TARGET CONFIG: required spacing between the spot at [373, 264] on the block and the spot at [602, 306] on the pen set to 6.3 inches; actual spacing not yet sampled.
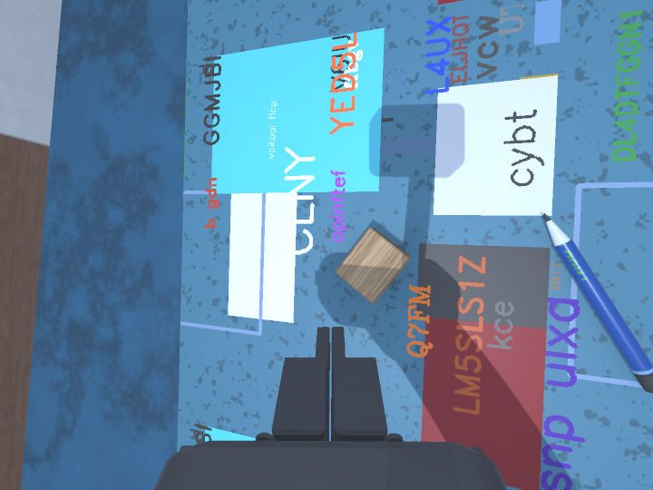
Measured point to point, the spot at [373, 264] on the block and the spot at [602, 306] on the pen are 5.5 inches apart.
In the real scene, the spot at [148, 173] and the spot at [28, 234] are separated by 60 inches, point to point.
